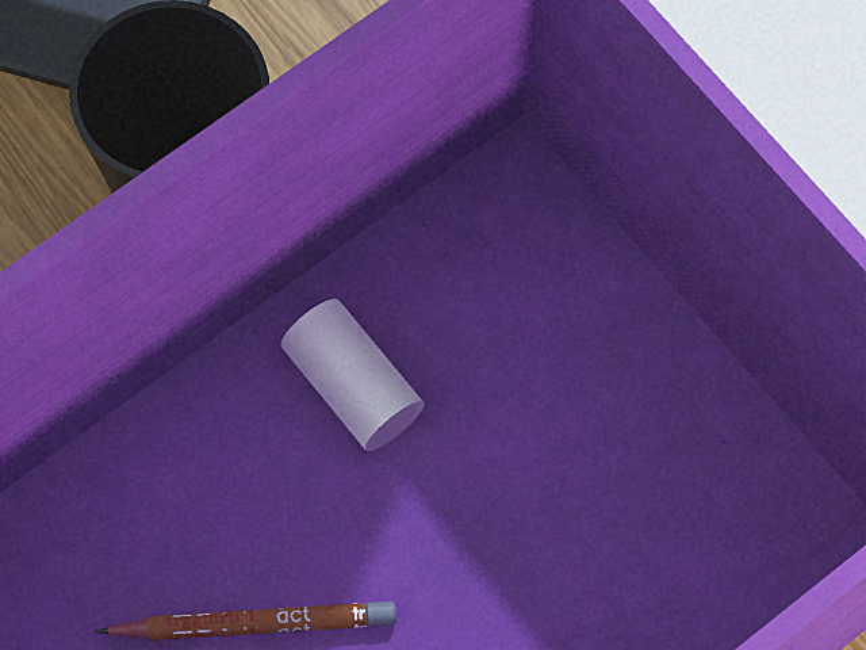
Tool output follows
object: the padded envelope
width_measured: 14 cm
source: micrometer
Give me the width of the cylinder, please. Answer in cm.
2.9 cm

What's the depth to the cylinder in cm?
101.6 cm

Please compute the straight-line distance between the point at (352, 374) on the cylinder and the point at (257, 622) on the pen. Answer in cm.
10.2 cm

